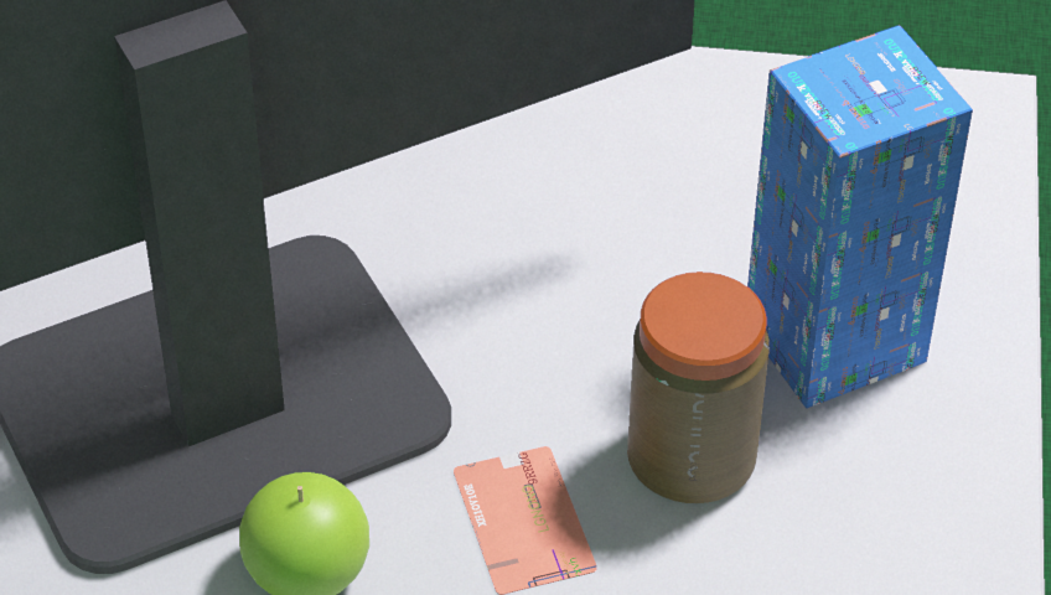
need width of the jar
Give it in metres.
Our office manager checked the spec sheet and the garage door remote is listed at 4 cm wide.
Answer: ~0.07 m
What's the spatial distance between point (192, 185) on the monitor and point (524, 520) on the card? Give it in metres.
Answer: ~0.26 m
